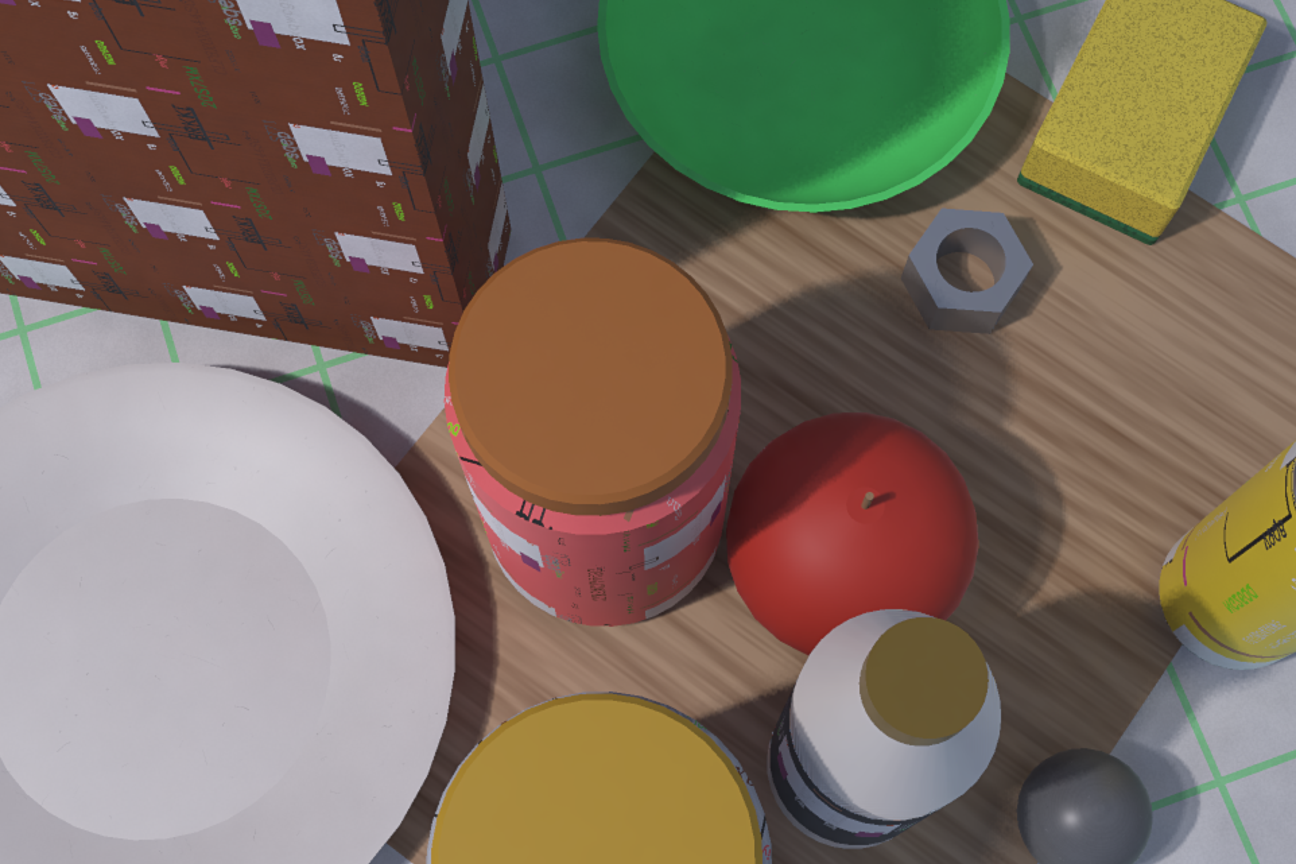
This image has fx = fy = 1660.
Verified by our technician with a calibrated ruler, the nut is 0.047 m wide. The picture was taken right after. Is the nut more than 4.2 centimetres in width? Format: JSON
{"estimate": true}
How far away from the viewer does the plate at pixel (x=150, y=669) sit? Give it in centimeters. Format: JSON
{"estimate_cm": 68.2}
